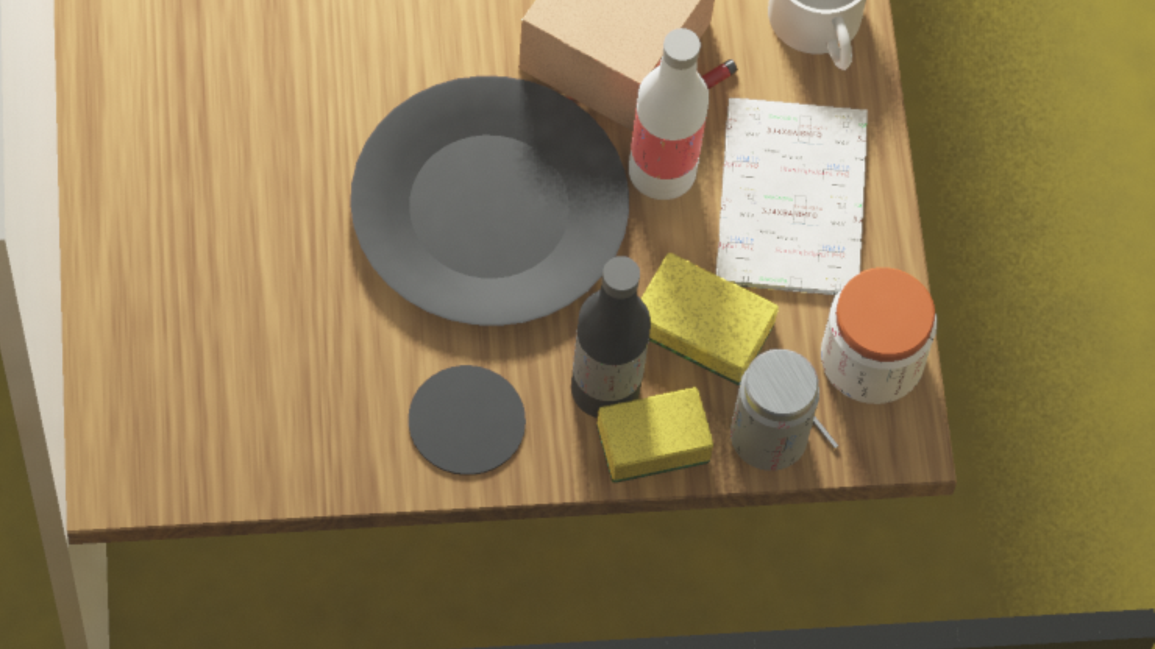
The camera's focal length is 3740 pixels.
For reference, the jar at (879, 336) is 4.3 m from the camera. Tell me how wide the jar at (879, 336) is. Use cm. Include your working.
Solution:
Depth ≈ 430.0 cm (your figure)
Endpoints: (829, 319), (928, 352)
Size in pixels = √((928 - 829)² + (352 - 319)²) = 104 px
Physical size = depth · size in pixels / focal length = 430.0 · 104 / 3740 = 12.0 cm
